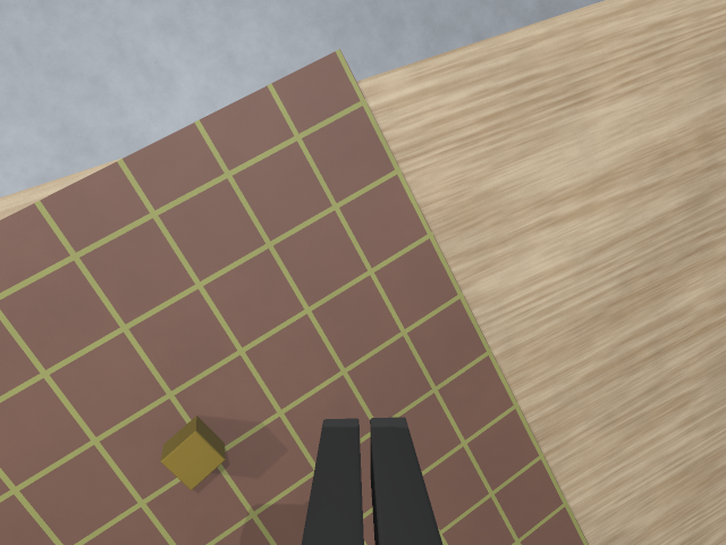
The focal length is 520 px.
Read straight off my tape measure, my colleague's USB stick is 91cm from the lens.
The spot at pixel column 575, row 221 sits 36cm from the camera.
